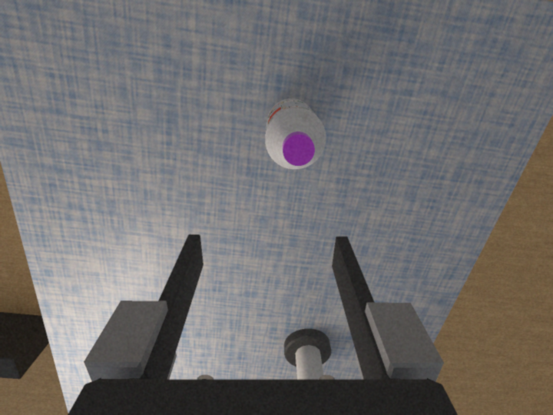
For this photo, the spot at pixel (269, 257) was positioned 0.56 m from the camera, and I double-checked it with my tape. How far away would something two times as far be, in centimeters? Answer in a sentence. That would be 112 cm.
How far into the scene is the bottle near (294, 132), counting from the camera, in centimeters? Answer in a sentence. Seen from the camera, the bottle near (294, 132) lies at a depth of 31.9 cm.
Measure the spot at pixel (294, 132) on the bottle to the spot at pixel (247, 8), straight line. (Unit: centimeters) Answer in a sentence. The Euclidean distance from the spot at pixel (294, 132) on the bottle to the spot at pixel (247, 8) measures 20 cm.
